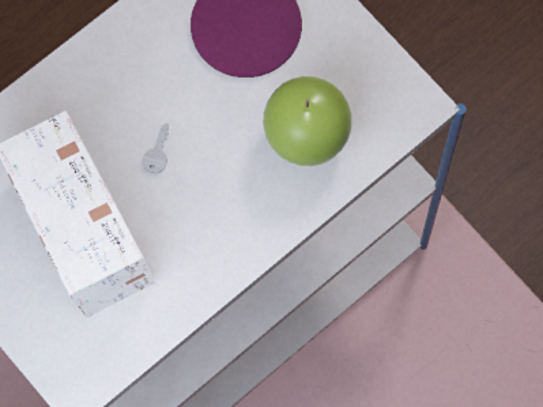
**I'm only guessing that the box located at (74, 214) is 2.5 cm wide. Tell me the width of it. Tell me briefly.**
The width of the box located at (74, 214) is 5.7 cm.

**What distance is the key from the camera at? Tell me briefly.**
The distance between the lens and the key is 105.2 cm.

